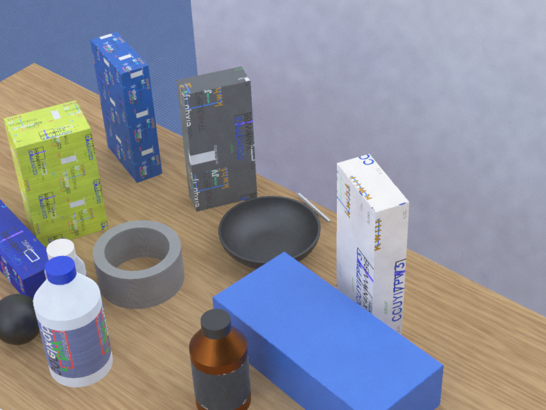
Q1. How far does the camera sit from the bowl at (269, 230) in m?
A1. 1.363 m

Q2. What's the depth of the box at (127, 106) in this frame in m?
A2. 1.375 m

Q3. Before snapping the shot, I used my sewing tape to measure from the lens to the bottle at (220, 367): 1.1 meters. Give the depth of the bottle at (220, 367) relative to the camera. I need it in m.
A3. 1.1 m

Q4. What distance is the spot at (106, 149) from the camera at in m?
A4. 1.533 m

